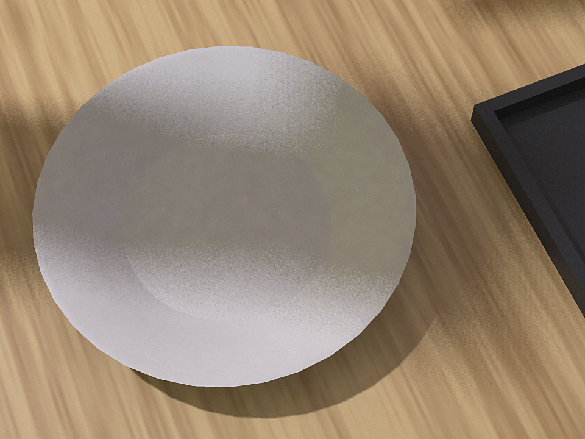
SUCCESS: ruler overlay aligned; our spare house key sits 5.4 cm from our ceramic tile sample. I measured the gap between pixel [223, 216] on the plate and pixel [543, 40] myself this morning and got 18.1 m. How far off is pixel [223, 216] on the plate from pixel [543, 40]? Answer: Roughly 18.1 cm. The 18.1 m figure must have the wrong number or unit.
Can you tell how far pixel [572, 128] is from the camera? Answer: 53.2 cm.
